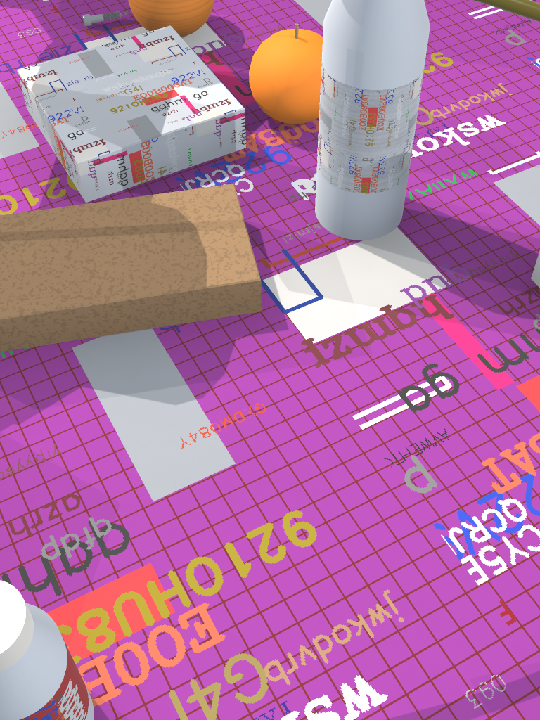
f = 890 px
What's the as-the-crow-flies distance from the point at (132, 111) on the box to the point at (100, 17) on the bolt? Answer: approximately 183 mm
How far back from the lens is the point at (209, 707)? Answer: approximately 398 mm
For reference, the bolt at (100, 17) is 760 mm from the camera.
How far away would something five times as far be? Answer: 3800 mm
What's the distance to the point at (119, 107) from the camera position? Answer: approximately 629 mm
